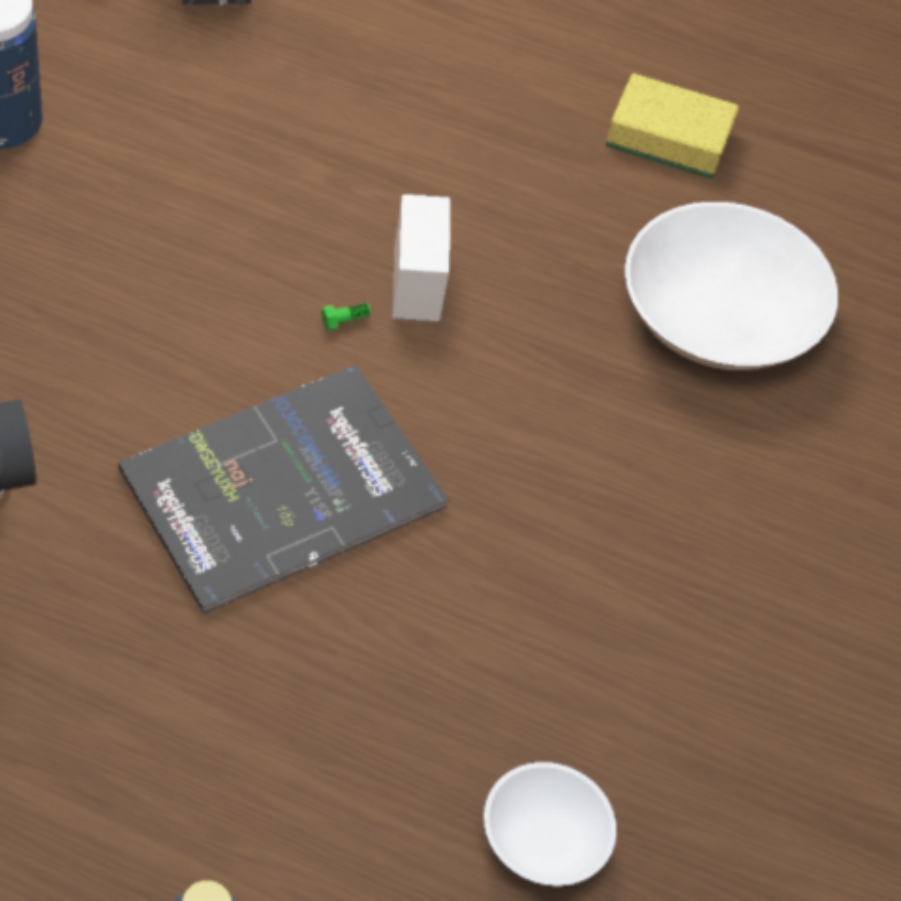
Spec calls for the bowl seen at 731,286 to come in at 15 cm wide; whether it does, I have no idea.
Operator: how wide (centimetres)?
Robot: 17 cm.
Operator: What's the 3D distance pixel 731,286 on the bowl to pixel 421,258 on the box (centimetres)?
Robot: 27 cm.
